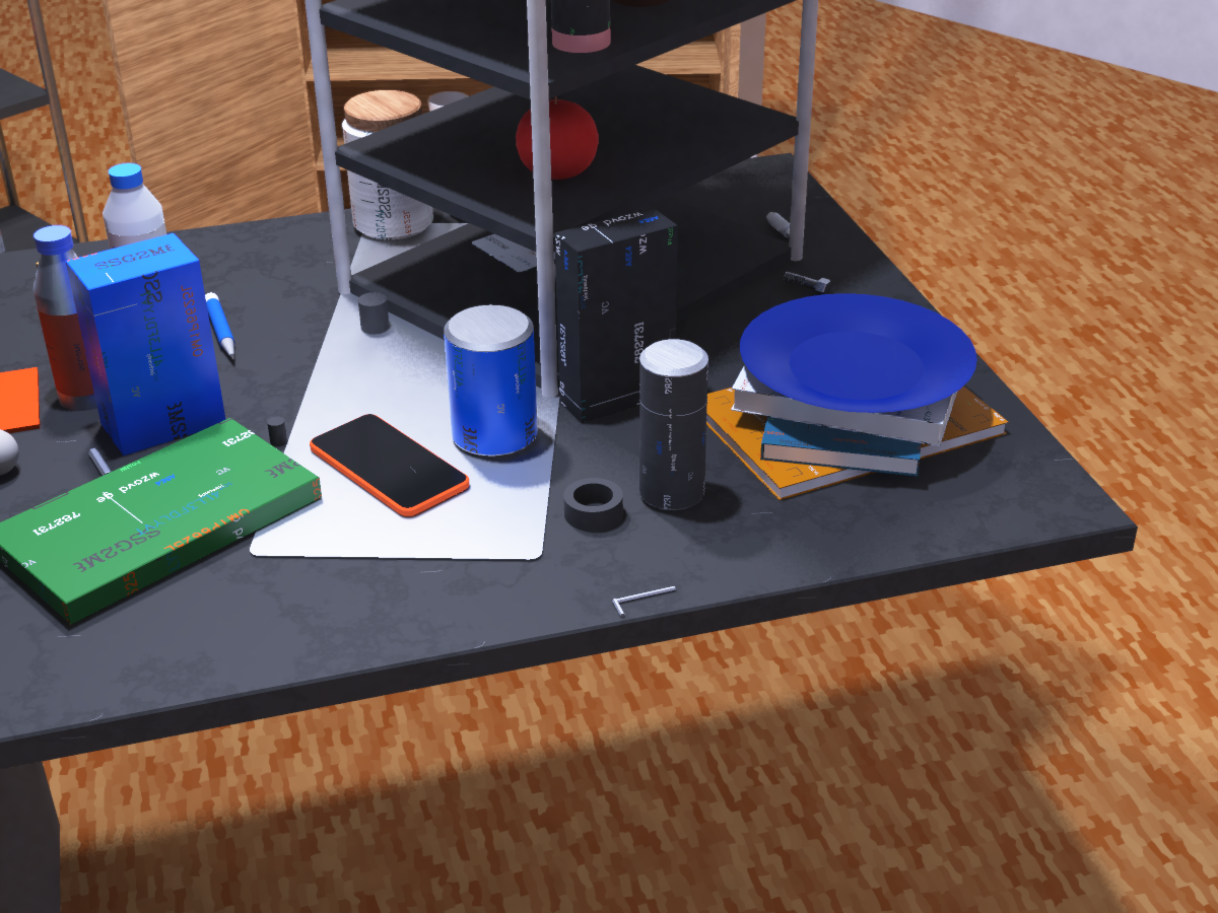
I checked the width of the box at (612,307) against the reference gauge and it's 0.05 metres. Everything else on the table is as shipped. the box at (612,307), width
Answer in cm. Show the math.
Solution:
Physical size = 5.0 cm, as given
Answer: 5.0 cm
